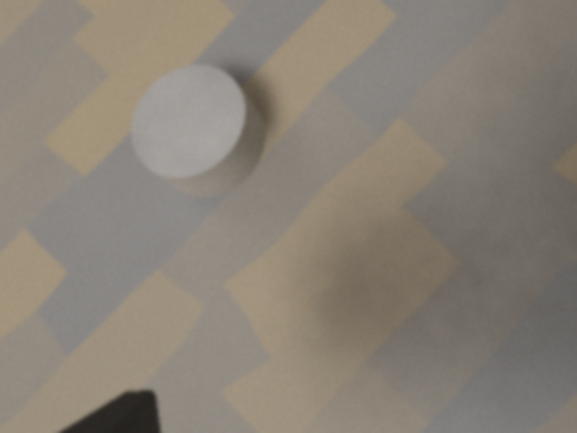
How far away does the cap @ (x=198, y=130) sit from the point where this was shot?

21.2 centimetres

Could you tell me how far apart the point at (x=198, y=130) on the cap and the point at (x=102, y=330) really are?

8.3 centimetres

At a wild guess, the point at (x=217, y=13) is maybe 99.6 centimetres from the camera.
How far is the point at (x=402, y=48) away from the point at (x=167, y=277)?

12.3 centimetres

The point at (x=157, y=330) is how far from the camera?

21.6 centimetres

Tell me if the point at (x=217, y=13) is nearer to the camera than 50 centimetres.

Yes

